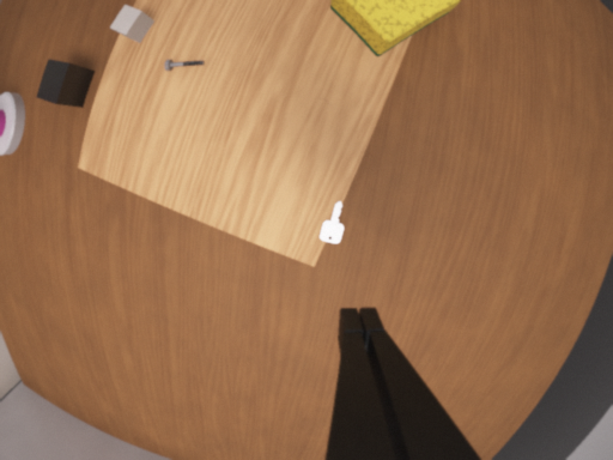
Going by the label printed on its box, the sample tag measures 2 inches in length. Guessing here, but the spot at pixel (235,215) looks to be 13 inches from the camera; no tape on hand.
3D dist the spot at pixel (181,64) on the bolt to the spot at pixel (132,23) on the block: 2.9 inches
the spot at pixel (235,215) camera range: 10.3 inches
